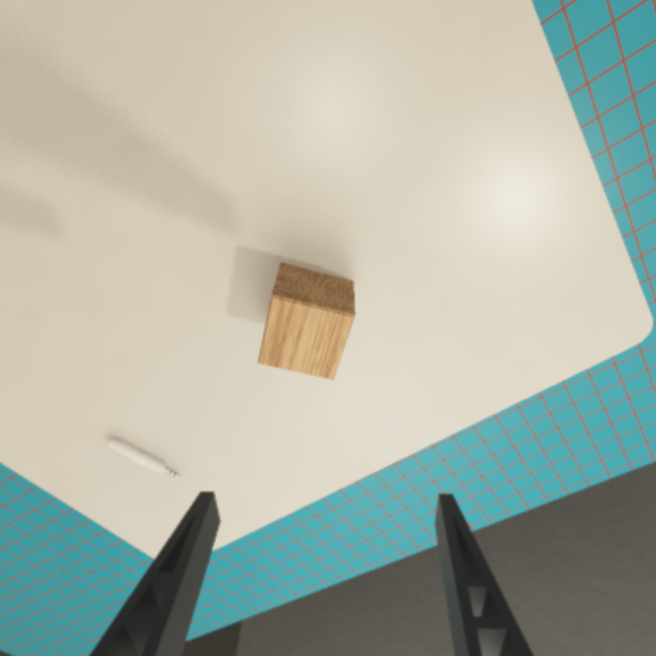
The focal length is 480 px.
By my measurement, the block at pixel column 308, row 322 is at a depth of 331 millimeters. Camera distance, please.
331 millimeters.
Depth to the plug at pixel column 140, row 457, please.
465 millimeters.
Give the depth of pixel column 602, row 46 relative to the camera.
297 millimeters.
